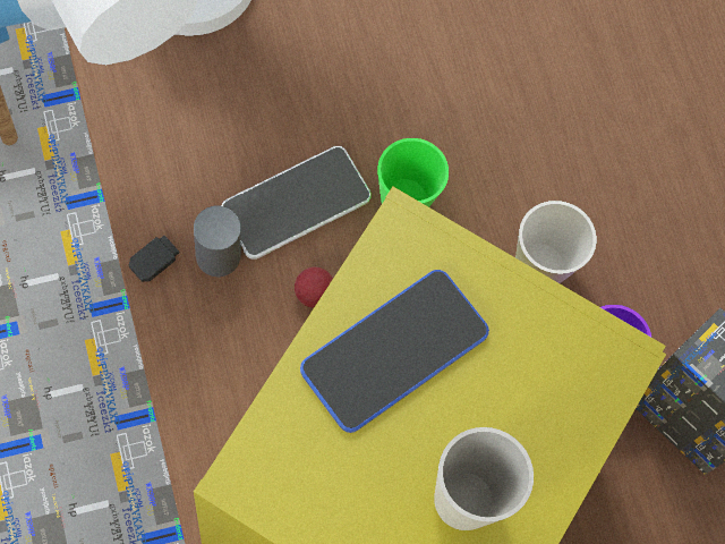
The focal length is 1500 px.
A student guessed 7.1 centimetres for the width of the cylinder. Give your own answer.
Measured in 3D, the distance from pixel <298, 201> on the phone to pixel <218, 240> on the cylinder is 12.7 centimetres.
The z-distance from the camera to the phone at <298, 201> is 149.7 centimetres.
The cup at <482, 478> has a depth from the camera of 112.5 centimetres.
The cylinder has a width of 4.3 centimetres.
